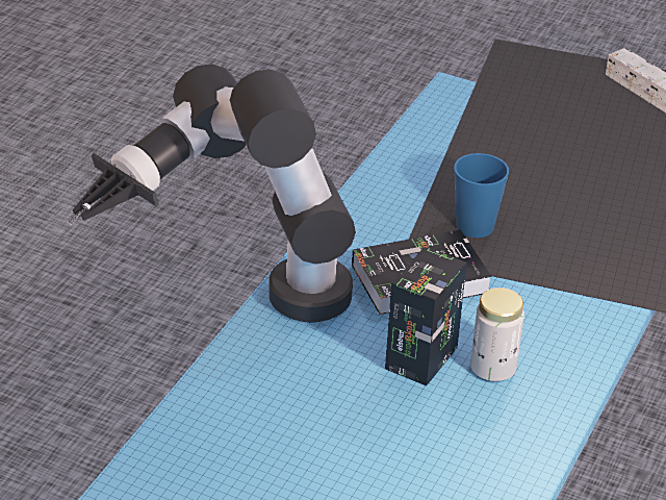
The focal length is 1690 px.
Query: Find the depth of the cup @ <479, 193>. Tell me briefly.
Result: 8 feet, roughly.
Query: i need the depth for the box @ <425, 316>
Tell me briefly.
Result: Estimated at 7 feet.
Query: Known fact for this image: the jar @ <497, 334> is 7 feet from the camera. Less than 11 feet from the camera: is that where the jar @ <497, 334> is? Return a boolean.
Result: True
